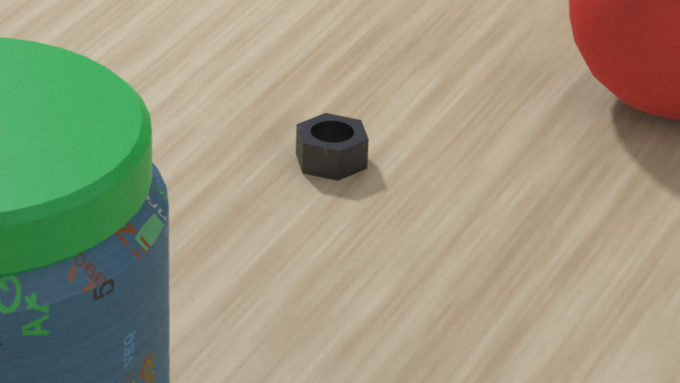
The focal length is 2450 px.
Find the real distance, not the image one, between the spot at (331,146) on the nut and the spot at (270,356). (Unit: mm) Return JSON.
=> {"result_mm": 92}
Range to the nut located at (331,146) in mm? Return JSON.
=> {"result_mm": 702}
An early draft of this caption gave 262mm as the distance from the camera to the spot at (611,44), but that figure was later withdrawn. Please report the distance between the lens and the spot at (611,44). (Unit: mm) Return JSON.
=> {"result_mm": 715}
